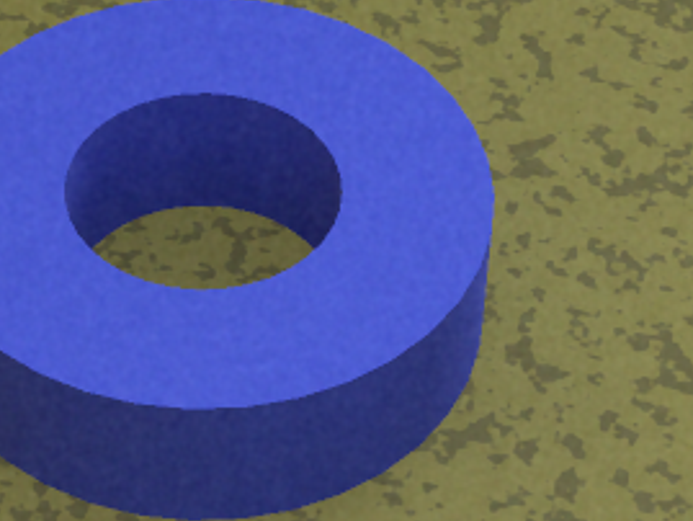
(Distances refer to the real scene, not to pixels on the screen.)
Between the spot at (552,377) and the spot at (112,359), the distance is 2.2 inches.
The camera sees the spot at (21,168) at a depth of 13.1 inches.
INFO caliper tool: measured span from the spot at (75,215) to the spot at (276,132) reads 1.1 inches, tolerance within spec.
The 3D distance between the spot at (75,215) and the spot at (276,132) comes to 1.1 inches.
